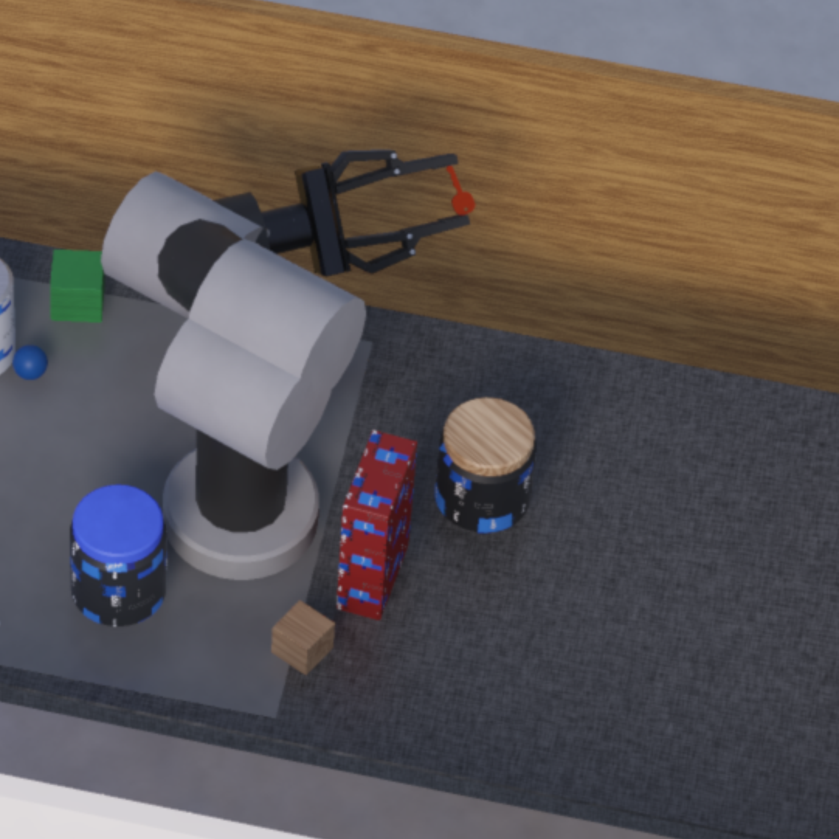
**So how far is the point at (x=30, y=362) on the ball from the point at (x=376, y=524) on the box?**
My estimate is 0.43 meters.

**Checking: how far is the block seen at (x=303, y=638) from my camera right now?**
The depth is 3.76 meters.

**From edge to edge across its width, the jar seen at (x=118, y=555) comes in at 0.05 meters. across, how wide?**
0.05 meters

